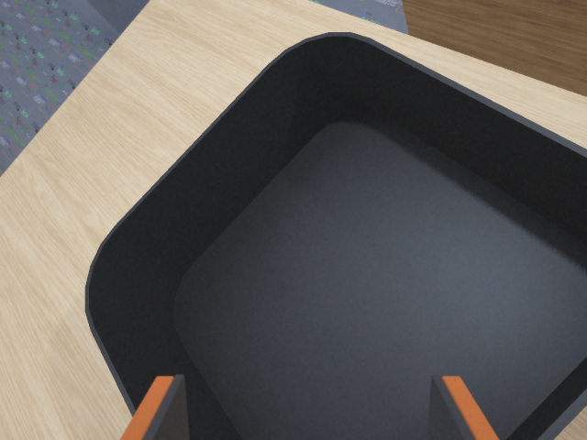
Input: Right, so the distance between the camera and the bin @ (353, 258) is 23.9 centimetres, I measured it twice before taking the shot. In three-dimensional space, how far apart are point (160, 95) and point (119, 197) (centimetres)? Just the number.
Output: 9.7
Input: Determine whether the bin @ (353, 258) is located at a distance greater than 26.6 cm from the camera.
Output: No
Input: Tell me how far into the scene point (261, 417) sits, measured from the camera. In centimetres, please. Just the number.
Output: 22.7
